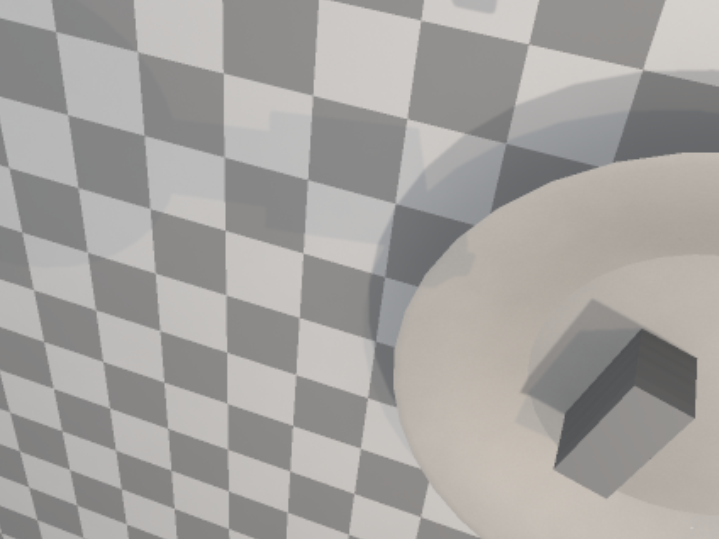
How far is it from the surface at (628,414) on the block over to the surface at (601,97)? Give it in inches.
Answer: Roughly 3.4 in.
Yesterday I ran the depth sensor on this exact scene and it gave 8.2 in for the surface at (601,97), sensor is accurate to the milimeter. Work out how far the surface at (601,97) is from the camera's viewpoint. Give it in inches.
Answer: According to the information above, 8.2 in.
